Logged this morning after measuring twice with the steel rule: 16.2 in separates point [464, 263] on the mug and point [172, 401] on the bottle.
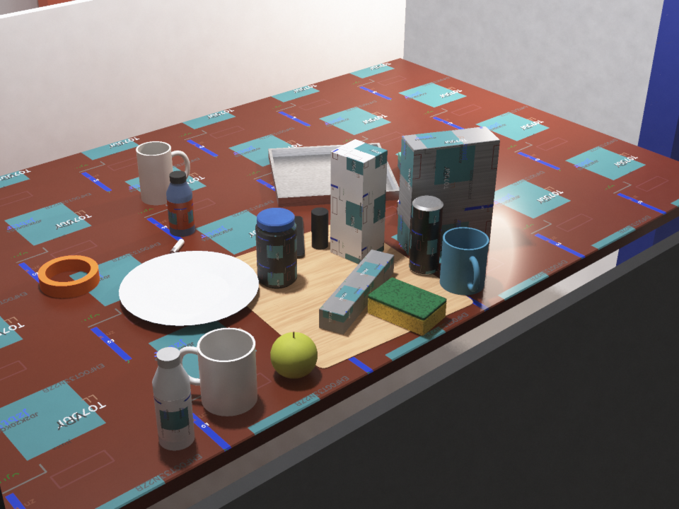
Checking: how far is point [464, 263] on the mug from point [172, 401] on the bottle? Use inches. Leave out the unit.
16.2

